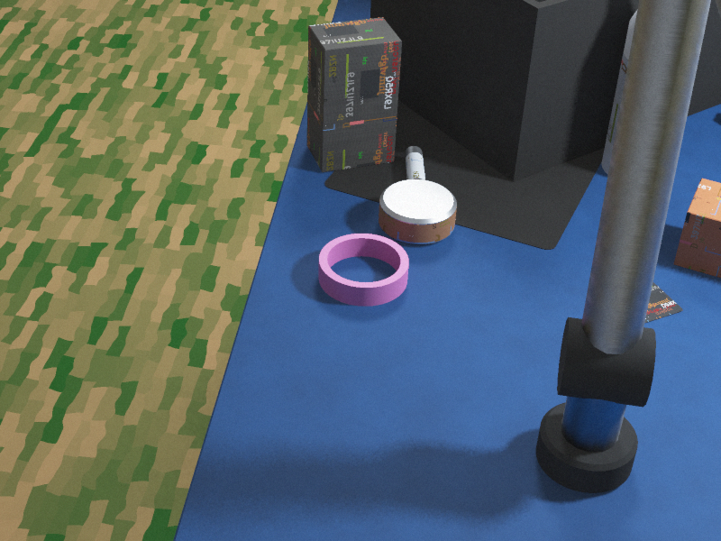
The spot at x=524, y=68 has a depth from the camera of 127.2 centimeters.
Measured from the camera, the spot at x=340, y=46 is 126.4 centimeters away.
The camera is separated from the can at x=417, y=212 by 123.5 centimeters.
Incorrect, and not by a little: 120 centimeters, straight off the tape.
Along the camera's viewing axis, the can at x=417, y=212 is 120 centimeters out.
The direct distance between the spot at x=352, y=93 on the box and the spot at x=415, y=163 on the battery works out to 10.9 centimeters.
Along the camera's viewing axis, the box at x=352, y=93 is 126.5 centimeters out.
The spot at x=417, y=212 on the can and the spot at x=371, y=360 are 20.3 centimeters apart.
